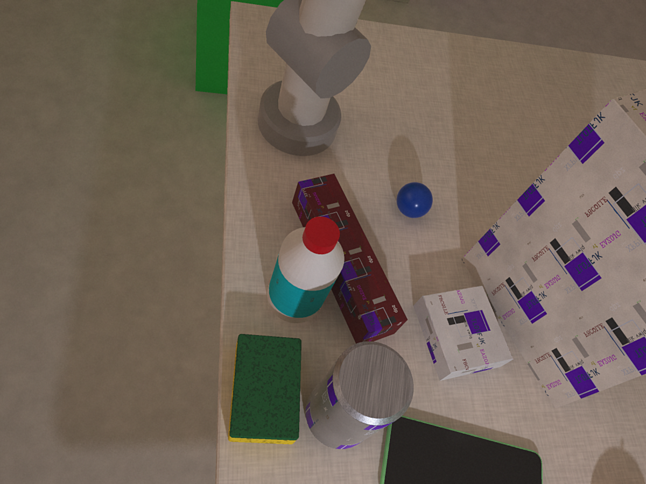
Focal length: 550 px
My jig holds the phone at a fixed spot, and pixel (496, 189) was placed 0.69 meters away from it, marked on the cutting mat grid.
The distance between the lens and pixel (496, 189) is 0.69 meters.
